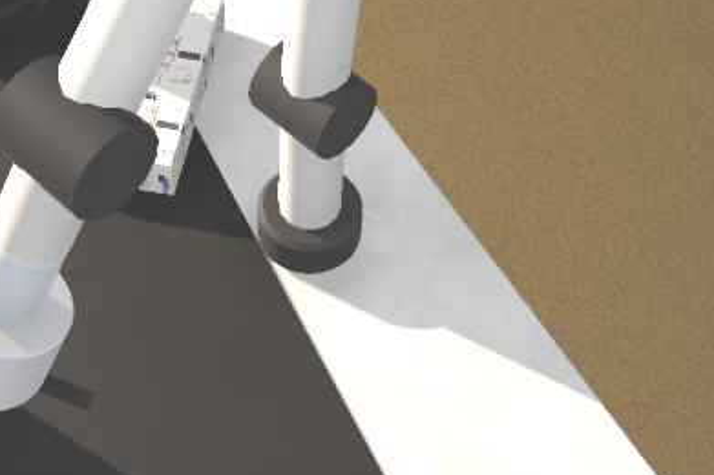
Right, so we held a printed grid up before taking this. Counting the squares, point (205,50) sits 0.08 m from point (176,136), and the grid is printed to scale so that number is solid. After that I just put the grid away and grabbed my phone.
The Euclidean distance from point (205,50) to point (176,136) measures 0.08 m.
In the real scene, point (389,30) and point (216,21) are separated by 1.03 m, point to point.
